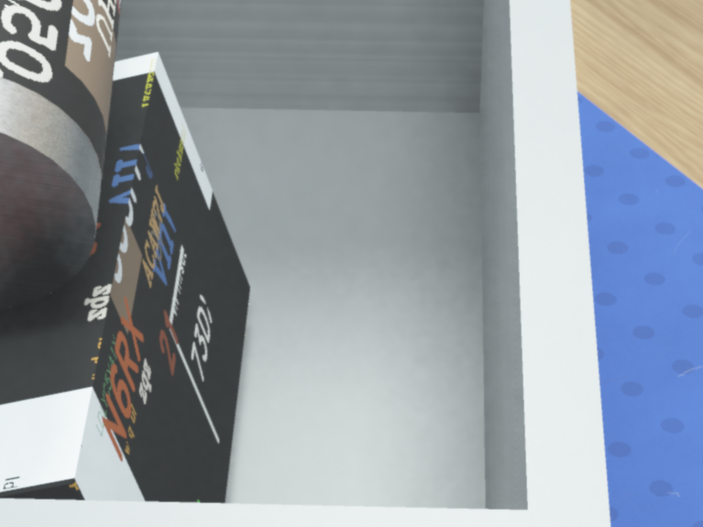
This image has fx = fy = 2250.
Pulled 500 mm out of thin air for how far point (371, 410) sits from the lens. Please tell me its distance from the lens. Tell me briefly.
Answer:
Somewhere near 654 mm.
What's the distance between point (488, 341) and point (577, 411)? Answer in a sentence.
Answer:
That's roughly 219 mm.
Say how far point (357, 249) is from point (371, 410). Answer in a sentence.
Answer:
It comes to 78 mm.
